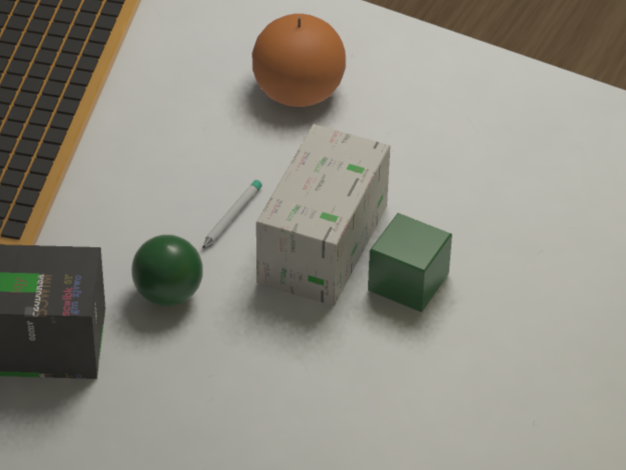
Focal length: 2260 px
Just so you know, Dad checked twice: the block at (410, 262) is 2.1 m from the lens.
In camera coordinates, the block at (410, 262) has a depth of 2.1 m.
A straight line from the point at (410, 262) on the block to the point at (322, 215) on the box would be 0.1 m long.
